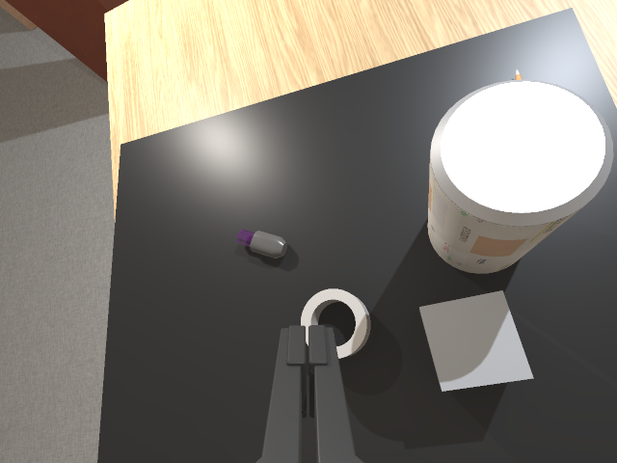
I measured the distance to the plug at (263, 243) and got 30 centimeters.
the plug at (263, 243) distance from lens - 30 centimeters
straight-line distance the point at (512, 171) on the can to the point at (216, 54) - 36 centimeters
